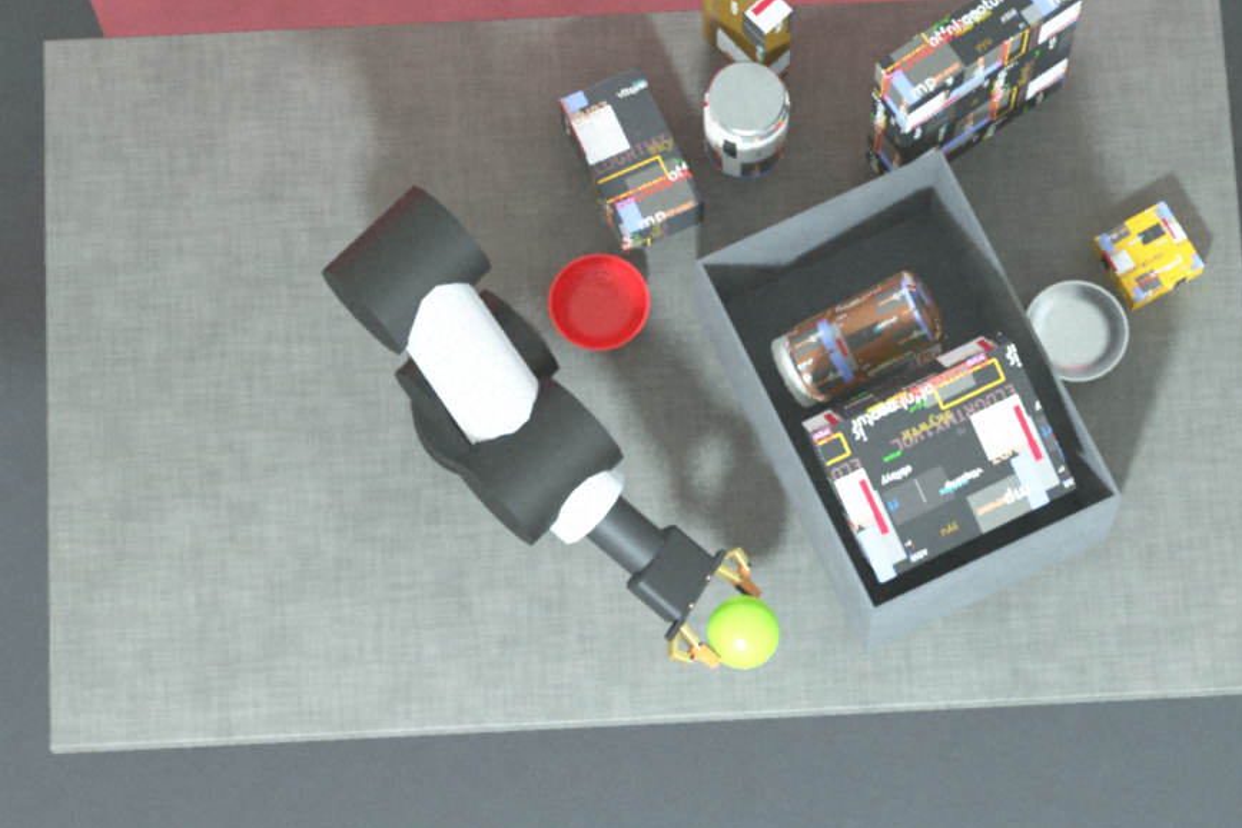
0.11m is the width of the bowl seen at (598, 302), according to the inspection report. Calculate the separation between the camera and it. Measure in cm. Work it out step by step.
True size ≈ 11.0 cm (as stated)
Edge pixels: (548, 302), (648, 302)
Apparent size = 648 - 548 = 100 px
Focal length ≈ 4260 px
Depth = focal length × true size / apparent size = 4260 × 11.0 / 100 = 468.6 cm
